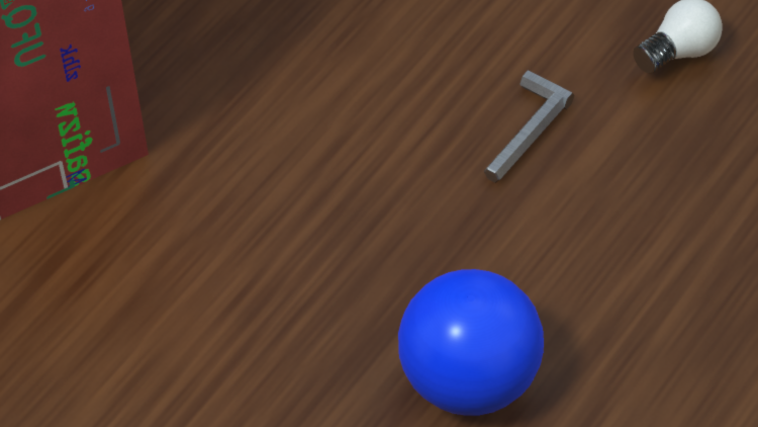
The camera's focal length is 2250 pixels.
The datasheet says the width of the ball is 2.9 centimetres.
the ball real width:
2.9 centimetres
